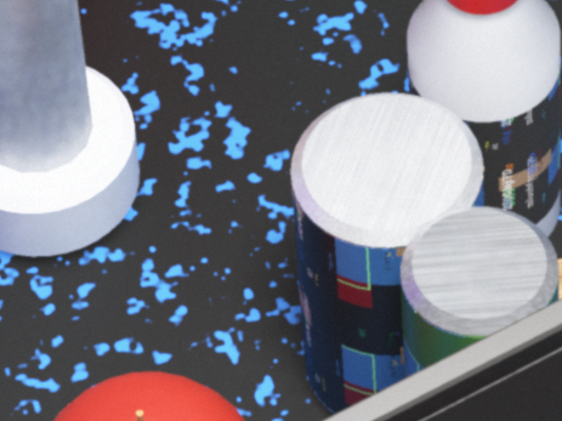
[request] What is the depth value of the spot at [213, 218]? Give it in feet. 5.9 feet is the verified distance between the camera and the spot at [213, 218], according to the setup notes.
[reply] 5.9 feet
